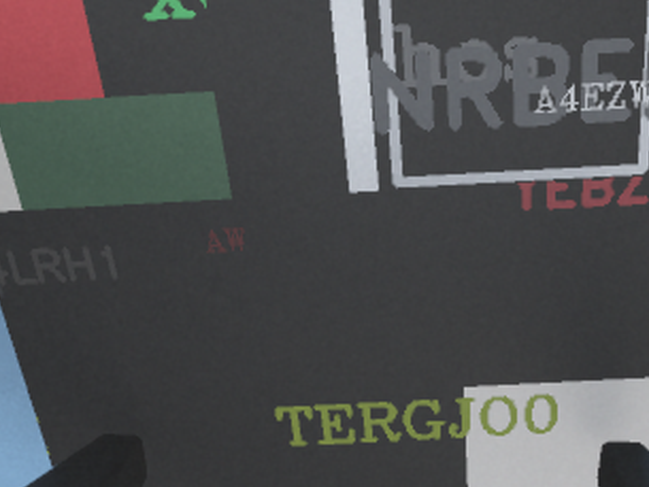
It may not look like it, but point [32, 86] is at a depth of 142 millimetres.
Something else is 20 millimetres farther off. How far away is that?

It works out to 162 millimetres.

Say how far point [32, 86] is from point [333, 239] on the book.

58 millimetres

